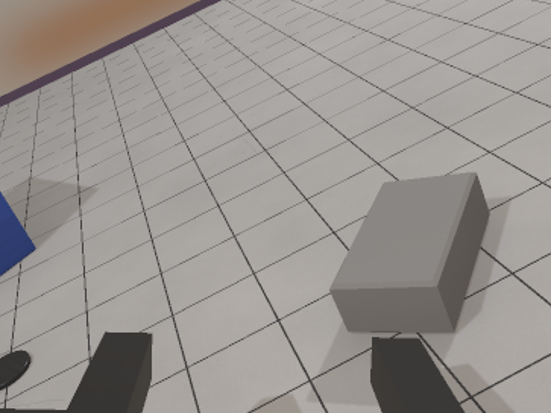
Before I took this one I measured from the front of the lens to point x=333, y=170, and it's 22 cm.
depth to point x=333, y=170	22 cm
